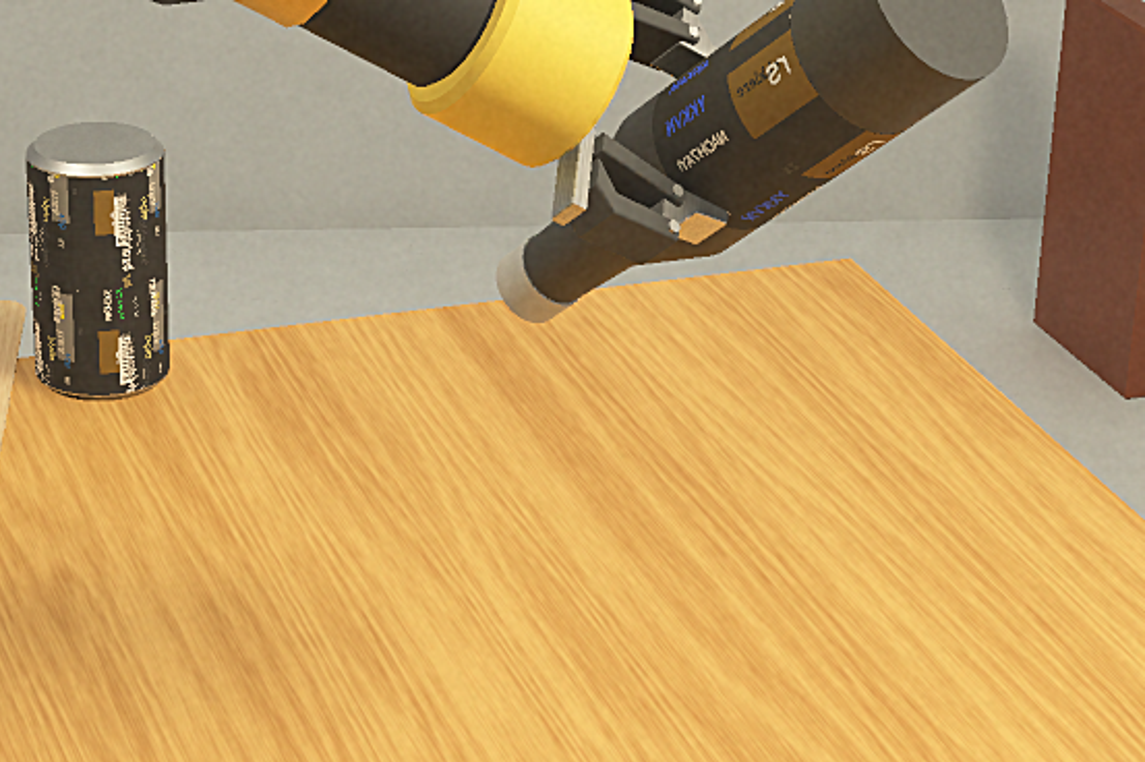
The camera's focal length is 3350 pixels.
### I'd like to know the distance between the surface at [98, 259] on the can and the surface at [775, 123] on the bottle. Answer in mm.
Around 520 mm.

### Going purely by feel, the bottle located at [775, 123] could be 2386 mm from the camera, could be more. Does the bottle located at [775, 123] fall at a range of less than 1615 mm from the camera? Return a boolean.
true

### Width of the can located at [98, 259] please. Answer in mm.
Probably around 64 mm.

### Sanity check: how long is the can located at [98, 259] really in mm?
Looks like 133 mm.

